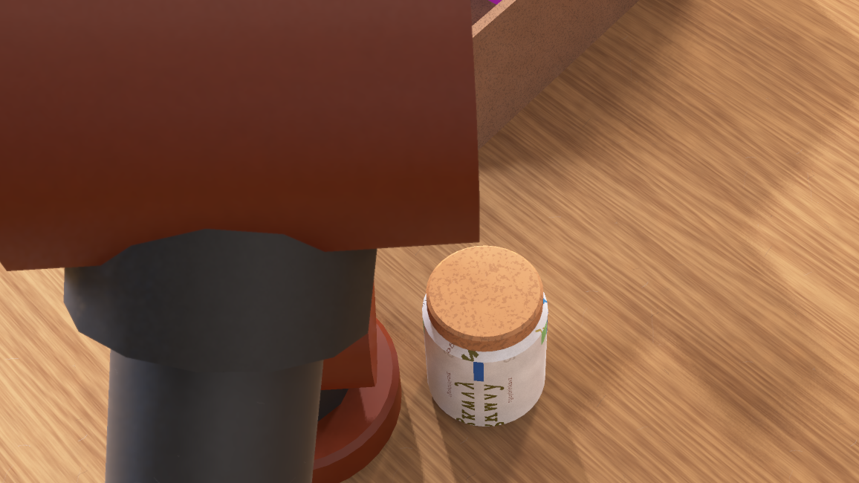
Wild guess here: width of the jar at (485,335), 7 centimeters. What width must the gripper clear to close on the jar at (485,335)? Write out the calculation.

Distance: about 83.3 cm
Edge pixels: (424, 336), (546, 336)
Size in pixels = 546 - 424 = 122 px
Focal length: about 1370 px
True size = distance * size in pixels / focal length = 83.3 * 122 / 1370 = 7.4 cm
